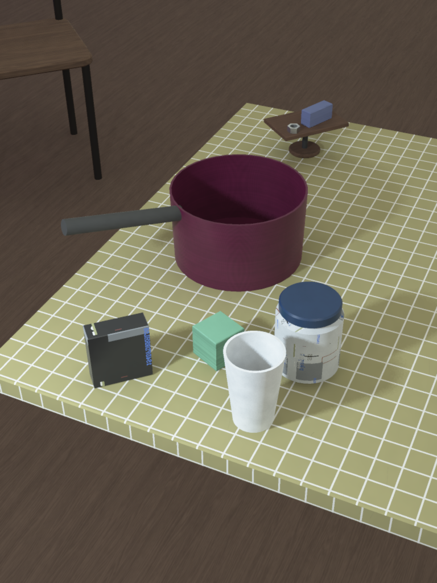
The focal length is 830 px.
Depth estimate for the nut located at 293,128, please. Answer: 144 cm
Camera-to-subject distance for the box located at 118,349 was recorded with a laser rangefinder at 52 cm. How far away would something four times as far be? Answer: 208 cm
